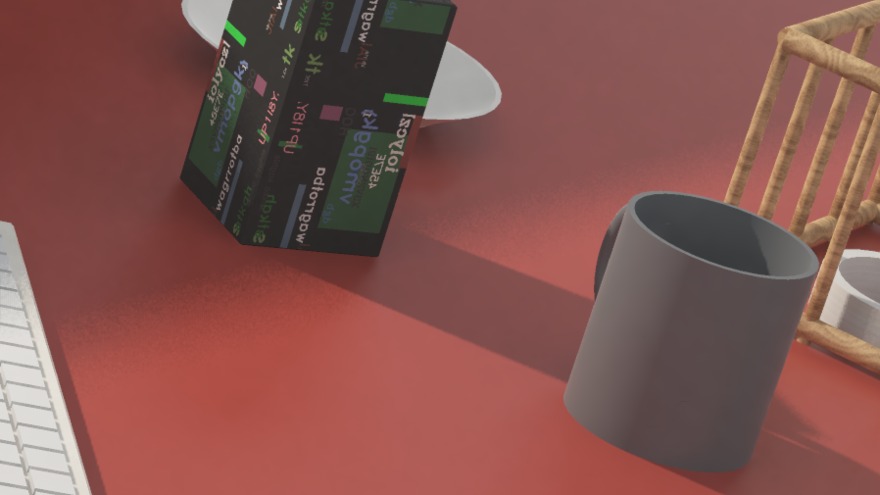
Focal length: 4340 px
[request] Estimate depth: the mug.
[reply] 1.87 m.
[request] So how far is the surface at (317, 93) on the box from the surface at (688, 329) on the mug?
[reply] 0.22 m.
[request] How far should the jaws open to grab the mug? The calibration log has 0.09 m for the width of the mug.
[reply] 0.09 m.
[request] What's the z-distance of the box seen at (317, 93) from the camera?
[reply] 2.02 m.
